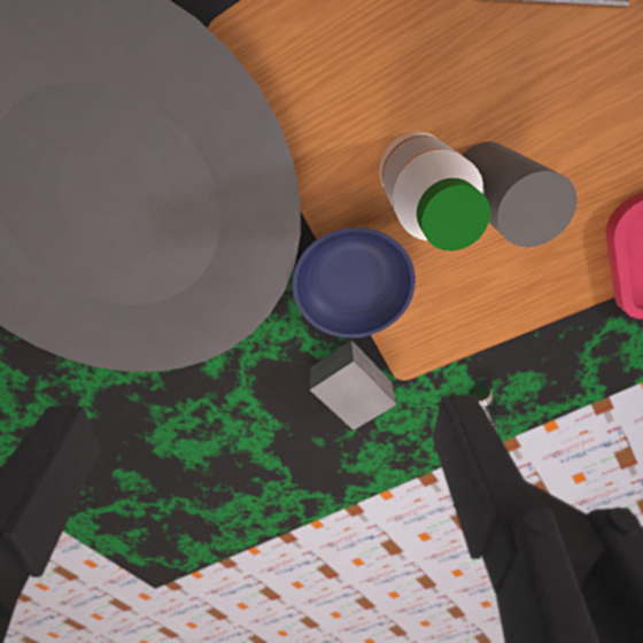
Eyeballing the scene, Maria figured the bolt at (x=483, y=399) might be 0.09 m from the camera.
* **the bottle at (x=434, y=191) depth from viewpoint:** 0.19 m
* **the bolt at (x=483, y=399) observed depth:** 0.36 m
